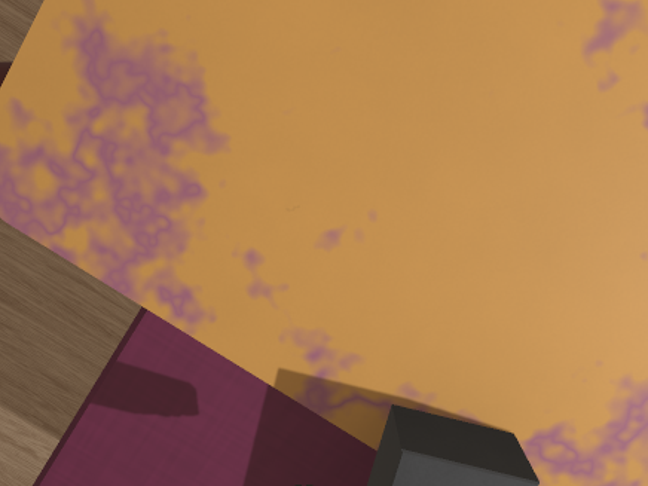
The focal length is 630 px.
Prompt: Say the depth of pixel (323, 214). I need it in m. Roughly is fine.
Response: 0.17m

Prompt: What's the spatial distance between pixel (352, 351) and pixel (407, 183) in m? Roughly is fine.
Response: 0.05m

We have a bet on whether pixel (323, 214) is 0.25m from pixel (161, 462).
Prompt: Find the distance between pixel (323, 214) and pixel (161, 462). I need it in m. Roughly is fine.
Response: 0.09m

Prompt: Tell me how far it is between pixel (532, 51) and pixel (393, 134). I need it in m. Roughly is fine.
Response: 0.04m

